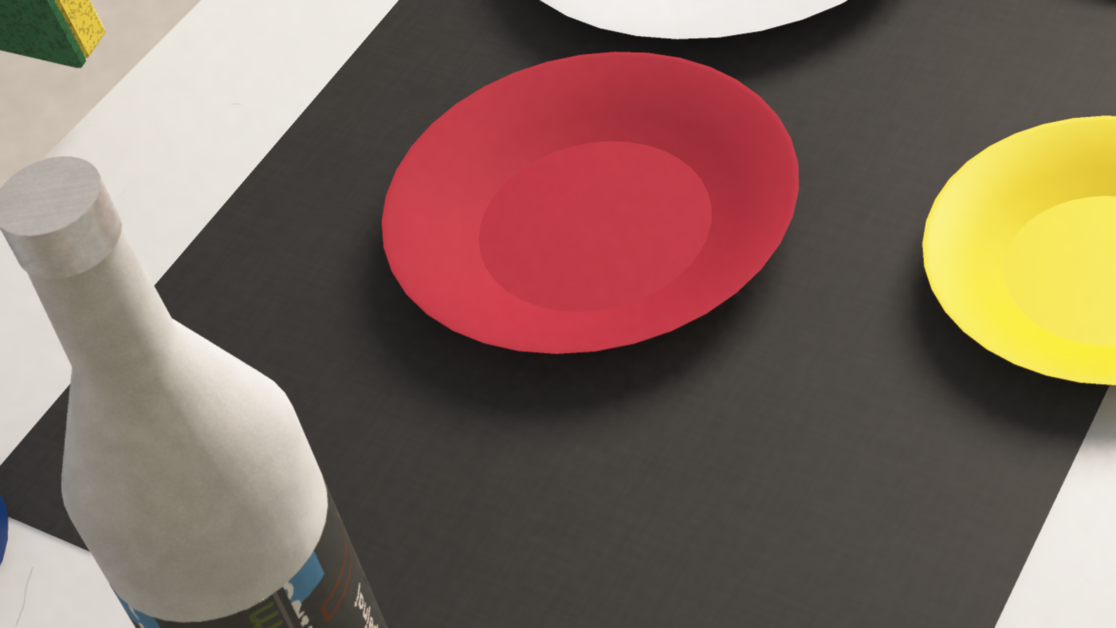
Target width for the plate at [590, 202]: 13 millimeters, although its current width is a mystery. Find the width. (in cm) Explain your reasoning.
Depth ≈ 88.8 cm
Opposite edges: (391, 269), (789, 136)
Apparent span = √((789 - 391)² + (269 - 136)²) = 420 px
Focal length ≈ 1970 px
Actual span = depth × apparent span / focal length = 88.8 × 420 / 1970 = 18.9 cm
